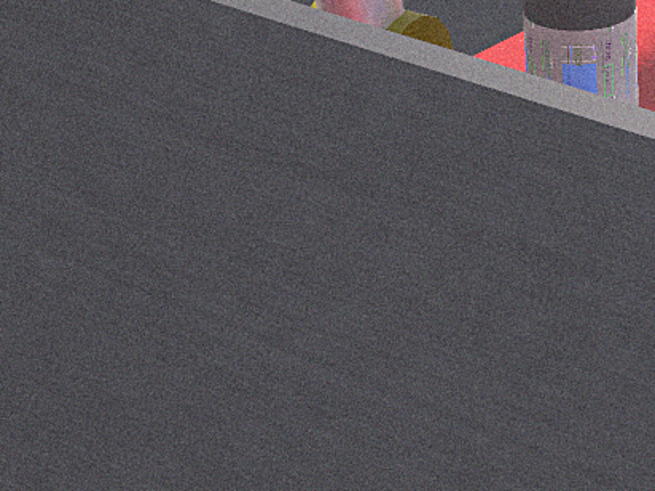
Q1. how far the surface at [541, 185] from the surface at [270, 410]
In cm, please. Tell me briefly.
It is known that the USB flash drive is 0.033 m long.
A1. The distance is about 24.4 centimeters.

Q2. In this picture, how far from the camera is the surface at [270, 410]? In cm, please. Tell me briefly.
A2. About 126.1 centimeters.

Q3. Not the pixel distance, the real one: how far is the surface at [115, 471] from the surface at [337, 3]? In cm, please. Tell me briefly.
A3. Somewhere around 52 centimeters.

